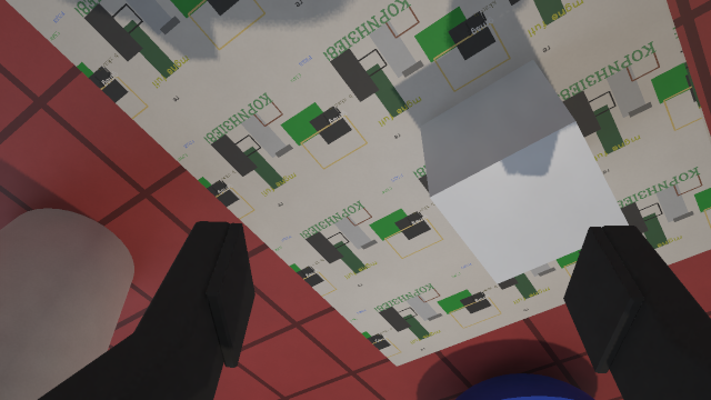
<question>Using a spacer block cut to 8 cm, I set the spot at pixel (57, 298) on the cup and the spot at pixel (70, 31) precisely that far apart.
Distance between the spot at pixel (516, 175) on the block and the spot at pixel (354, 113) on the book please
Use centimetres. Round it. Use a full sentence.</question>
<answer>Measured in 3D, the distance from the spot at pixel (516, 175) on the block to the spot at pixel (354, 113) on the book is 5 cm.</answer>
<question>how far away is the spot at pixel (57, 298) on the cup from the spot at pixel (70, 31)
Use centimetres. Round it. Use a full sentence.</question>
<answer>The spot at pixel (57, 298) on the cup and the spot at pixel (70, 31) are 8 cm apart.</answer>
